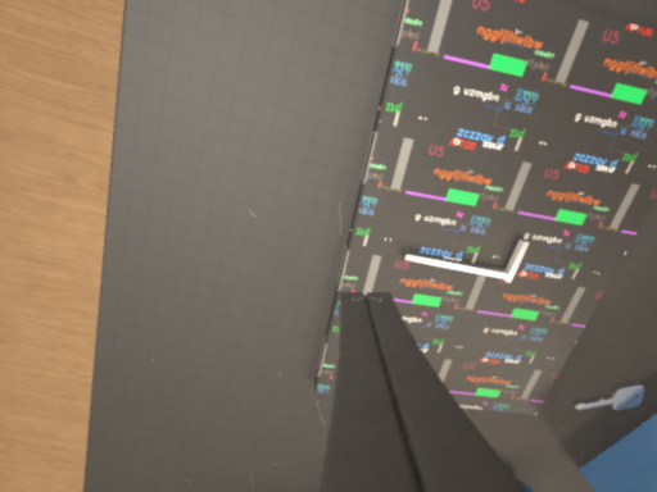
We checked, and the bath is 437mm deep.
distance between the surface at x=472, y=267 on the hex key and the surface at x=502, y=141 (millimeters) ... 70
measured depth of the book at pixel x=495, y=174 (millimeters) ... 195
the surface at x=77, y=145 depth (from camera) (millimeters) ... 999
